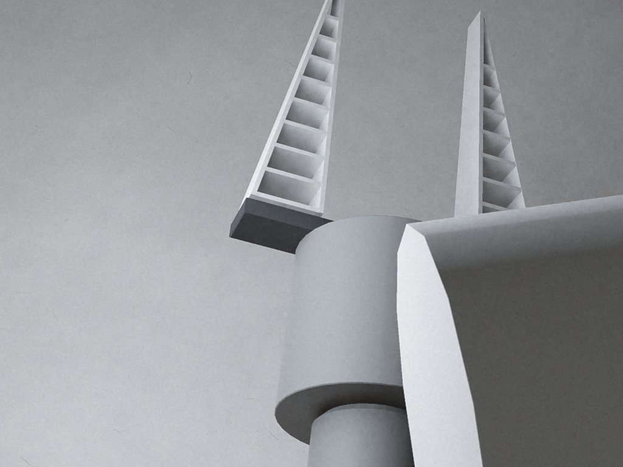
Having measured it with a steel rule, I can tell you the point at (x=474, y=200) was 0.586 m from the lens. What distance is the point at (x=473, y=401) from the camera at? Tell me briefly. Along the camera's viewing axis, the point at (x=473, y=401) is 0.265 m out.
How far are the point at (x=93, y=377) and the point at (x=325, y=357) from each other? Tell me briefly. The 3D distance between the point at (x=93, y=377) and the point at (x=325, y=357) comes to 0.329 m.
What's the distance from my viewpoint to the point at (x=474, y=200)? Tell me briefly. In camera coordinates, the point at (x=474, y=200) has a depth of 0.586 m.
